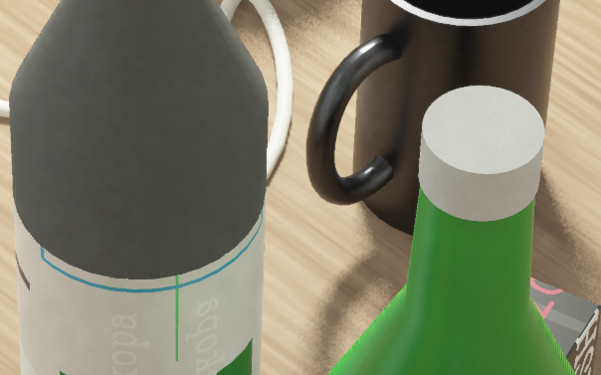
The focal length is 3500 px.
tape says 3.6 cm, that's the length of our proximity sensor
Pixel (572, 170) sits 126.4 cm from the camera.
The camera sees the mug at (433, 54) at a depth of 117.3 cm.
